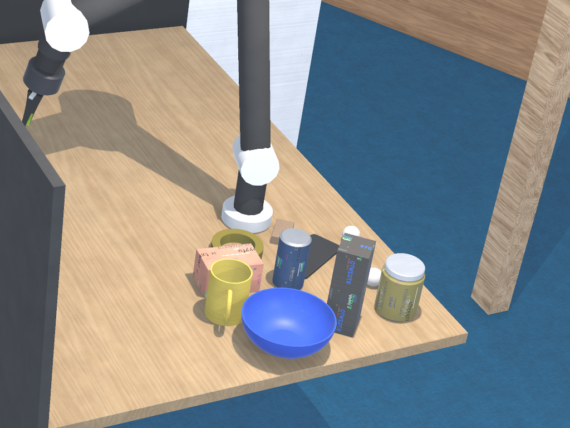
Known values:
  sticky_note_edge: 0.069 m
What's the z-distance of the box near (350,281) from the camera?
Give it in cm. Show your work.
Actual size ≈ 7.0 cm
Edges: (331, 281), (366, 288)
Size in the image = √((366 - 331)² + (288 - 281)²) = 36 px
Focal length ≈ 1460 px
Distance = focal length × actual size / size in the image = 1460 × 7.0 / 36 = 283.9 cm
